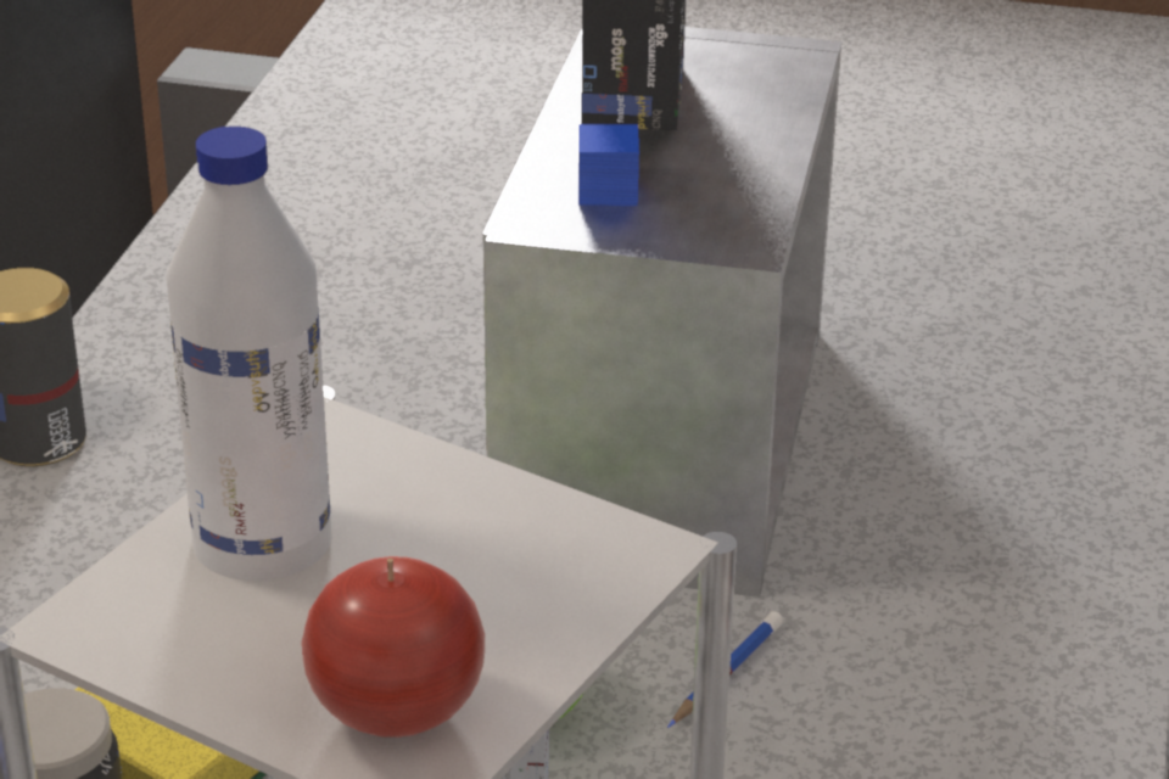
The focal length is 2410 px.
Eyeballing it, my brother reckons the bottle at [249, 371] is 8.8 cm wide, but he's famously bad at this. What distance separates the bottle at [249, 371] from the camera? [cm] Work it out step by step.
Real size ≈ 6.4 cm
Endpoints: (175, 358), (320, 348)
Apparent size = √((320 − 175)² + (358 − 348)²) = 145 px
Depth = focal length × real size / apparent size = 2410 × 6.4 / 145 = 106.4 cm
